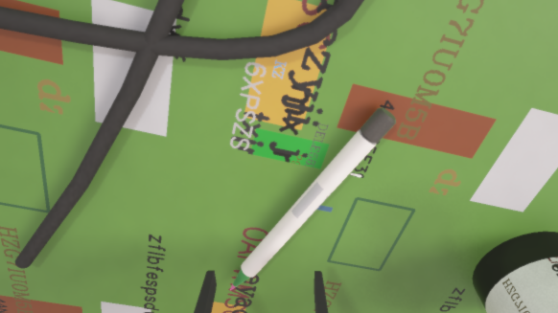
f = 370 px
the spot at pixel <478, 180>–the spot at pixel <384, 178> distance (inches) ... 1.5
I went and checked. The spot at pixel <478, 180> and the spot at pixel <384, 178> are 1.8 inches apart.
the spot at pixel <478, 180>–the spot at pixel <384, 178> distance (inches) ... 1.8
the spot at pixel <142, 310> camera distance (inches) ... 9.3
